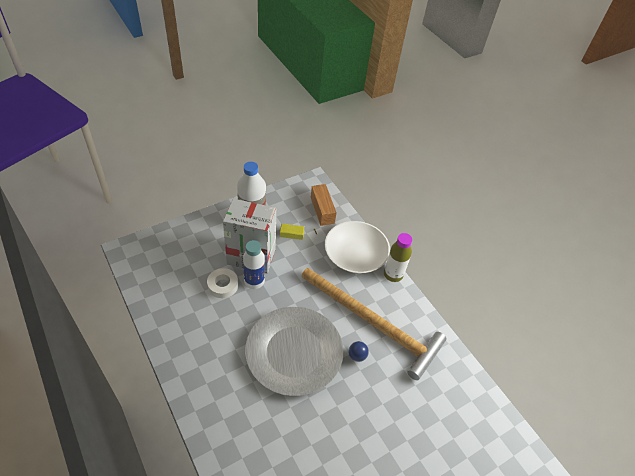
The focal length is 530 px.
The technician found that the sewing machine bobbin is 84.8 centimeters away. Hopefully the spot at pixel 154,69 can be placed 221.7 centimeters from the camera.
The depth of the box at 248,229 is 106.3 centimeters.
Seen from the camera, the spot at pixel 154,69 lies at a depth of 297.3 centimeters.
